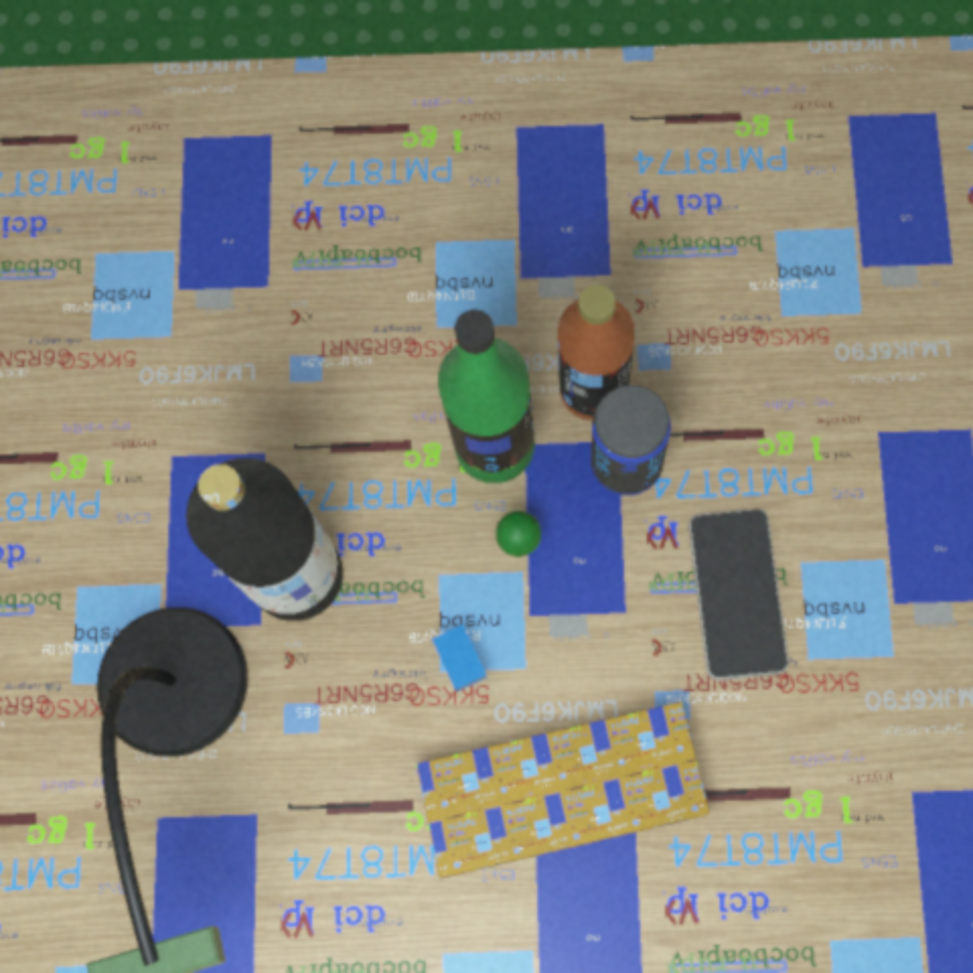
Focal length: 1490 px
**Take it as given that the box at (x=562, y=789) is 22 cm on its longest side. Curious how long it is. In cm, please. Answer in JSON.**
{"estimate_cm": 22}

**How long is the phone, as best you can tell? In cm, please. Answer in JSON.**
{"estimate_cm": 14}

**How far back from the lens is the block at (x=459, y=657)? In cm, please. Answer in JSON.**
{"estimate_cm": 123.4}

